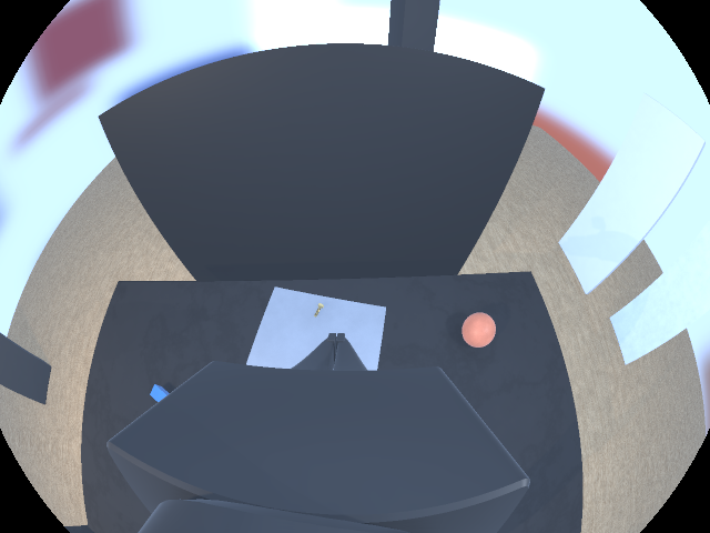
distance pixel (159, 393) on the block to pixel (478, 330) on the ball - 0.609 metres
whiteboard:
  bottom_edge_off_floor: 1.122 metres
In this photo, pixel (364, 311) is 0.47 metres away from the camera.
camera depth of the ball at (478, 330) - 0.383 metres
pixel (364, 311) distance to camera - 0.47 metres
